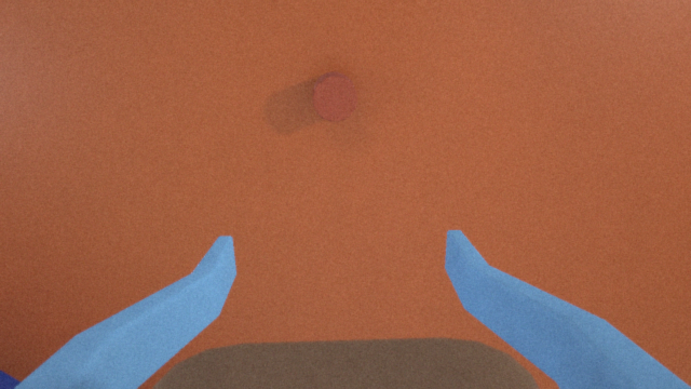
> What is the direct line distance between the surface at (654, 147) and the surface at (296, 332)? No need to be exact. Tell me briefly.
Just about 17 inches.
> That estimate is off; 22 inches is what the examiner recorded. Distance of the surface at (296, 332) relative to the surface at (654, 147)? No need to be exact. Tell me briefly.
22 inches
